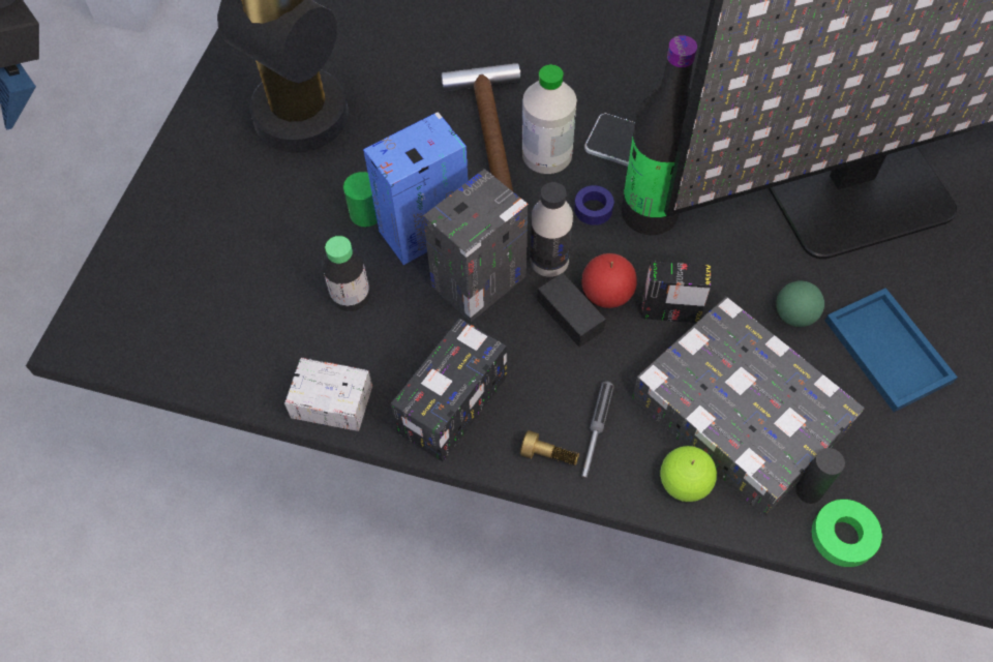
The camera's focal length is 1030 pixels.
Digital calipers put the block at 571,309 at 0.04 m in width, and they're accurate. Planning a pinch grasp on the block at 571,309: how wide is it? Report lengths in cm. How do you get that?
Real size ~ 4.0 cm (from the question)
Answer: 4.0 cm
